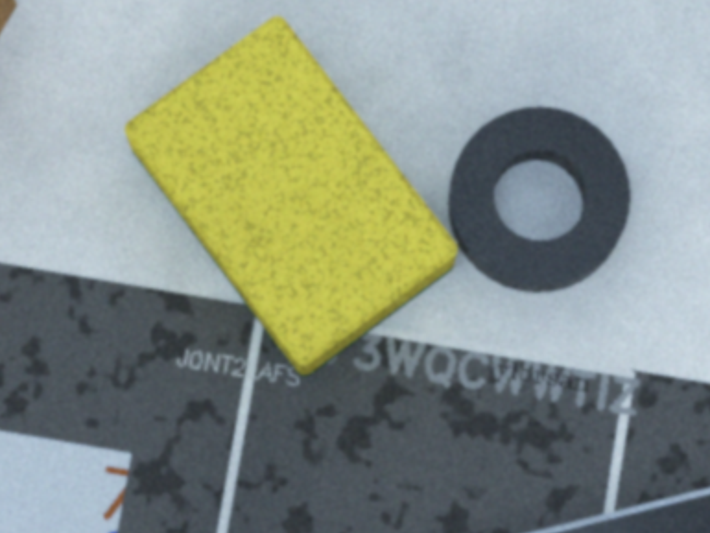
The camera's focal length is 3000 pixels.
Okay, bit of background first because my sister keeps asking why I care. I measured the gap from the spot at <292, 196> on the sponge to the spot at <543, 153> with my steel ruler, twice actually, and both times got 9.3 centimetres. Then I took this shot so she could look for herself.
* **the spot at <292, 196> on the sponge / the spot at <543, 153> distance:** 9.3 centimetres
